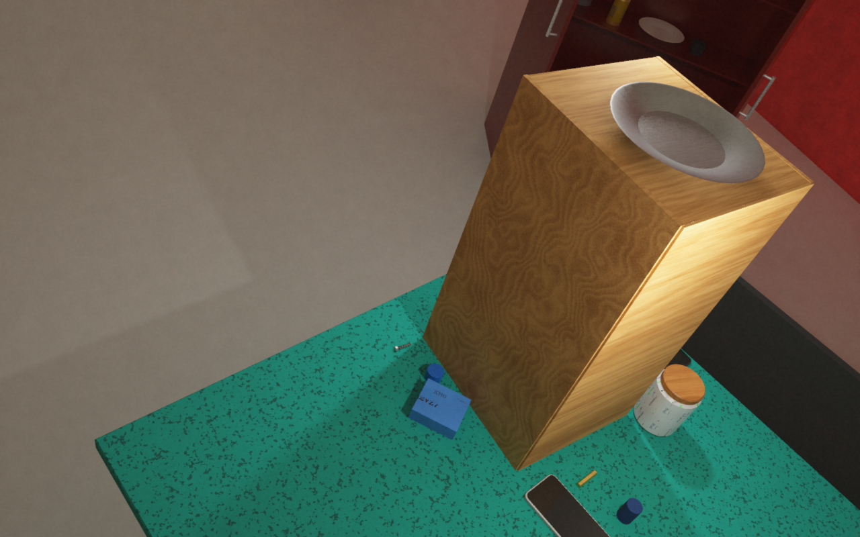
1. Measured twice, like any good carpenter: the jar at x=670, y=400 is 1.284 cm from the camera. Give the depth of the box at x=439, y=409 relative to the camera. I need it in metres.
About 1.242 metres from the camera.
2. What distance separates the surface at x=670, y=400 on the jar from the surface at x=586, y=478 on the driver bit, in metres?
I'd say 0.208 metres.
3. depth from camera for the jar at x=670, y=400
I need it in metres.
1.284 cm can't be right. It looks like about 1.284 metres.
